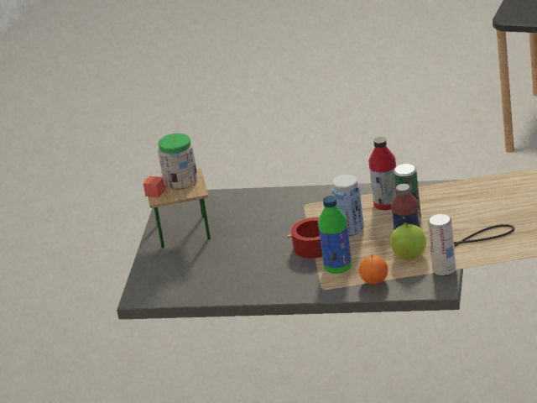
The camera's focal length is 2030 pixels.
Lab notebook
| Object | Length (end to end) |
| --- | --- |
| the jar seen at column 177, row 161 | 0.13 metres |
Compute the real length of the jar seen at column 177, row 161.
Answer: 0.13 metres
